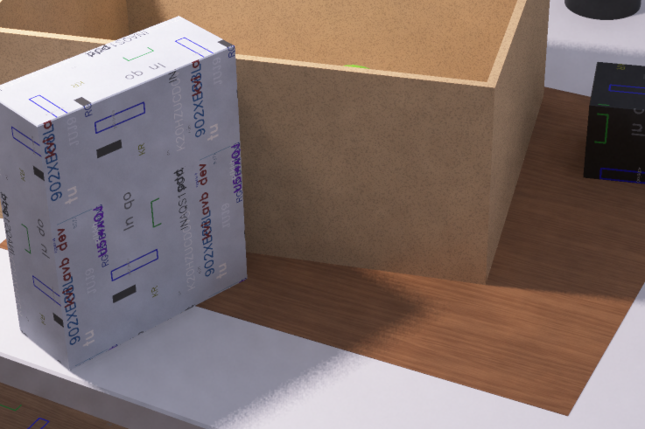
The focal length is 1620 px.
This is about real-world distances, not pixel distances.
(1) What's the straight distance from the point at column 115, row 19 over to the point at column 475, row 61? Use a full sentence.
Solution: The Euclidean distance from the point at column 115, row 19 to the point at column 475, row 61 measures 333 mm.
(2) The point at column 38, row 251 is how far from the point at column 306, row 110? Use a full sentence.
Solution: In the real scene, the point at column 306, row 110 and the point at column 38, row 251 are separated by 220 mm, point to point.
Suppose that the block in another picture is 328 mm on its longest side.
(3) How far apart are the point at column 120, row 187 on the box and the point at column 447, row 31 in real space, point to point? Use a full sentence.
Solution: Between the point at column 120, row 187 on the box and the point at column 447, row 31, the distance is 446 mm.
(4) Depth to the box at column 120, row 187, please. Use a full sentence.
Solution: The camera sees the box at column 120, row 187 at a depth of 1107 mm.
